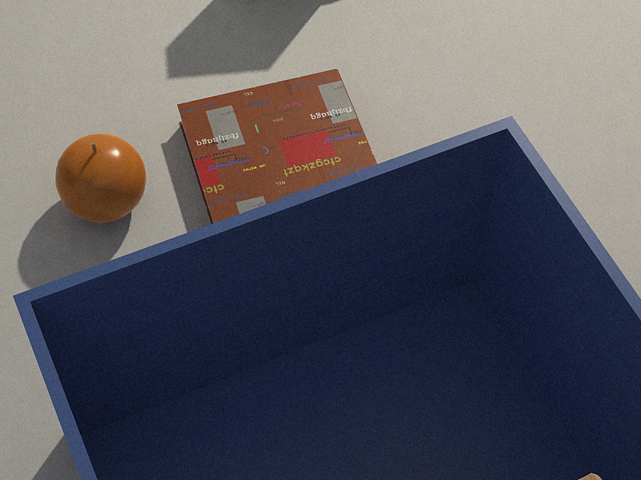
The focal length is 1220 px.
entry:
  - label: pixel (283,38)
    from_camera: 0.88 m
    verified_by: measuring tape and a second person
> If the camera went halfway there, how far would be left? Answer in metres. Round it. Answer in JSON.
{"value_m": 0.44}
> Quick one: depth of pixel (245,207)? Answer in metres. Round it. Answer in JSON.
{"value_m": 0.77}
